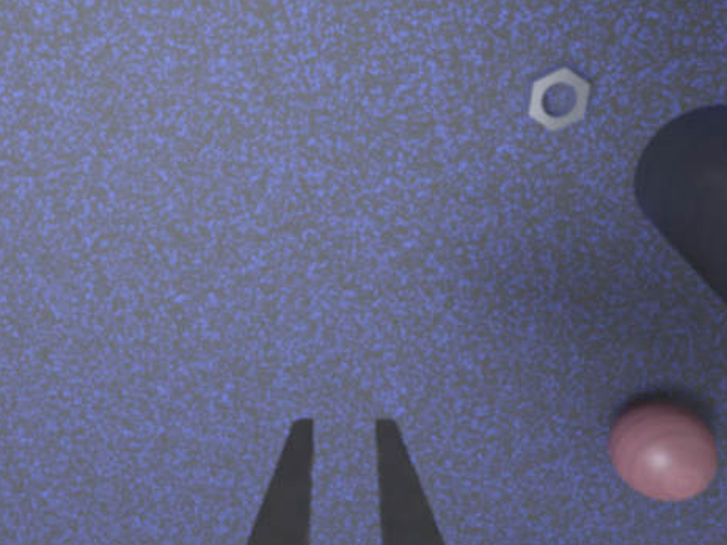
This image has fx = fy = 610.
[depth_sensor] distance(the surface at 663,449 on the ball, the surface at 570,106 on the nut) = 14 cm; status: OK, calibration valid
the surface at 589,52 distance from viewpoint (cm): 22.2
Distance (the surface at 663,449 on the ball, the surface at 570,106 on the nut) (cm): 14
